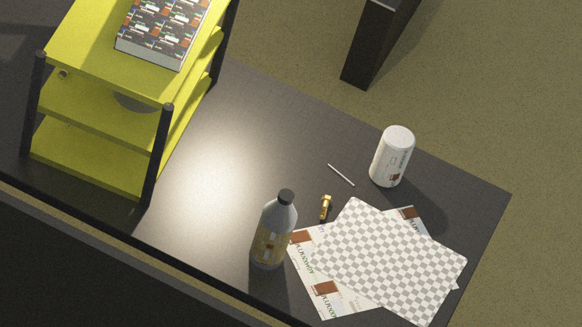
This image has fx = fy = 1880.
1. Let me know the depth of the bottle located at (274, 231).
3.46 m.
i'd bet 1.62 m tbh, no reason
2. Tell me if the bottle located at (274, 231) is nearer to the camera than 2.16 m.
No.
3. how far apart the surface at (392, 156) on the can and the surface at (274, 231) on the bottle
0.34 m.
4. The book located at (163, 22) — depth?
3.46 m.
